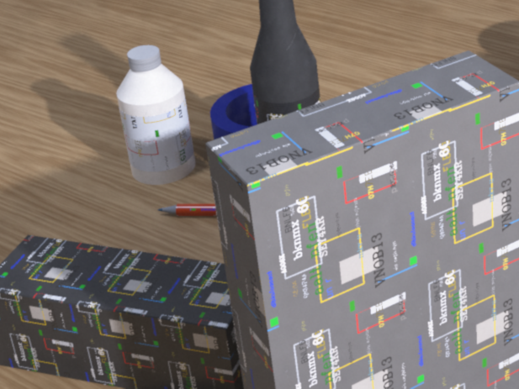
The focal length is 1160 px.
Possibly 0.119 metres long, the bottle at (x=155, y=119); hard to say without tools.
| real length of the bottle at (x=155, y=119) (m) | 0.137 |
